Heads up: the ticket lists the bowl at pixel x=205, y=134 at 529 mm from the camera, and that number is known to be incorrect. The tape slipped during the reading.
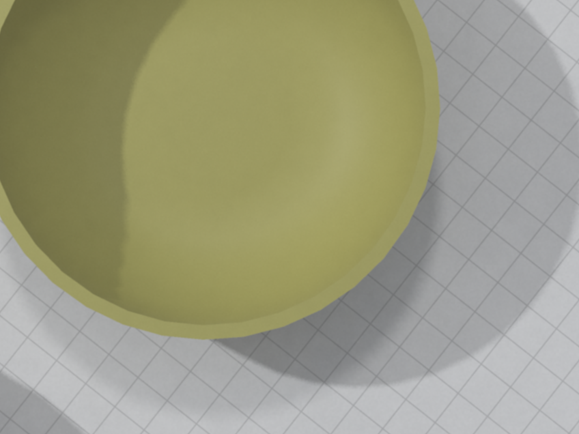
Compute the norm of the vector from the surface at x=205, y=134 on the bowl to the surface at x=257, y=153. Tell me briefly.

Approximately 12 mm.

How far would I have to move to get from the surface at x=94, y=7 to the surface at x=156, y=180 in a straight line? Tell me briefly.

About 40 mm, straight-line.

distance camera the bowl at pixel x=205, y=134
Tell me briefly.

Roughly 332 mm.

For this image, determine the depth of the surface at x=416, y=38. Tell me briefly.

309 mm, roughly.

